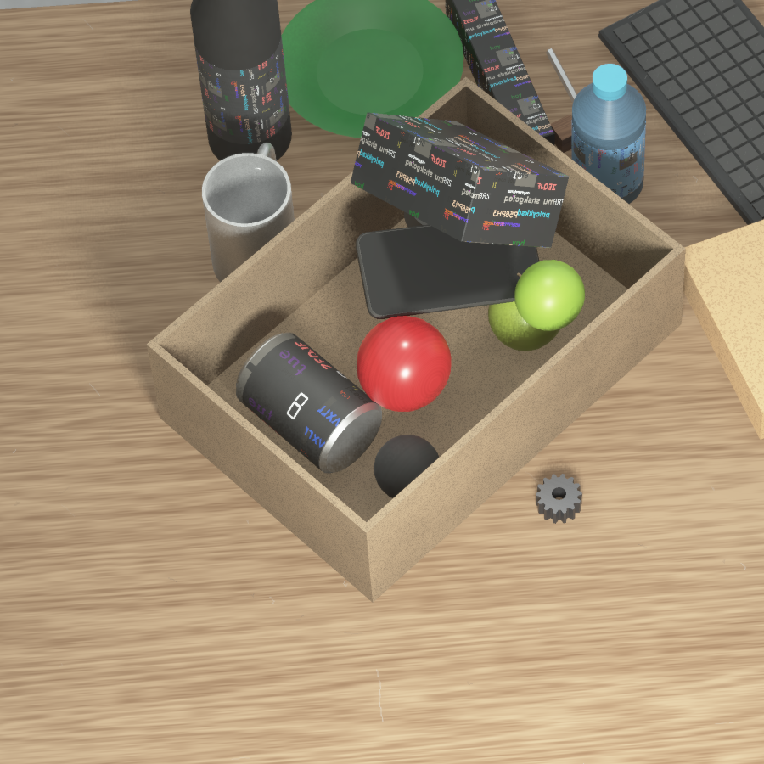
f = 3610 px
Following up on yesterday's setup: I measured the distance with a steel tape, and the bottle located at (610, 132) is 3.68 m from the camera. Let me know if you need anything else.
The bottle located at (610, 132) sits 3.68 m from the camera.
